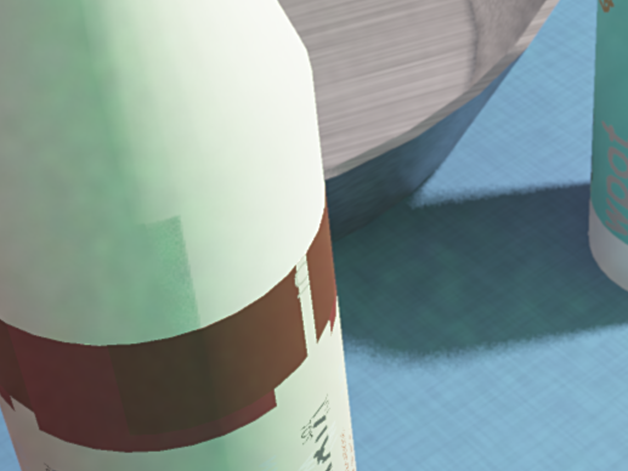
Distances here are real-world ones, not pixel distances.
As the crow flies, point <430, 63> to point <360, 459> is 138 mm.
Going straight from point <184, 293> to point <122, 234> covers 15 mm.
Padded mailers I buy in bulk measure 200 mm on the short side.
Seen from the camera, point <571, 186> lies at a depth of 426 mm.
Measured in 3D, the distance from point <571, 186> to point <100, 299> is 217 mm.
